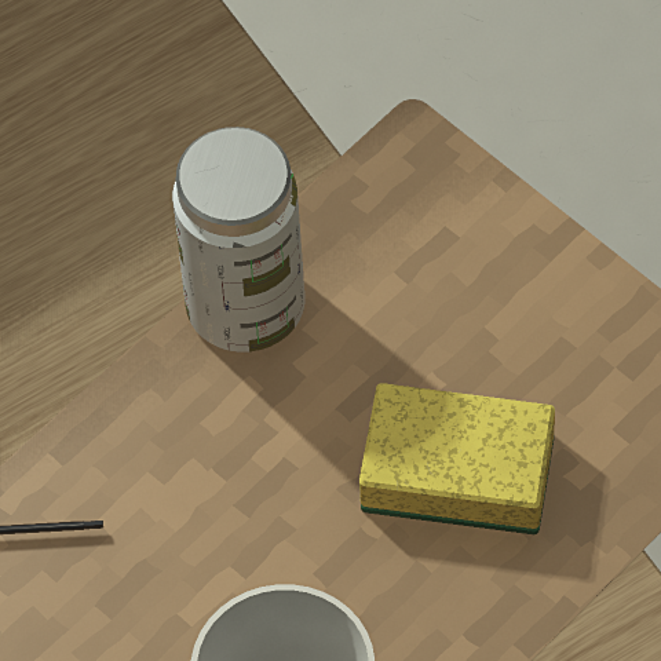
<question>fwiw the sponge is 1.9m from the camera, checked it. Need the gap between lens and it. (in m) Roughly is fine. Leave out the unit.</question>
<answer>1.9</answer>
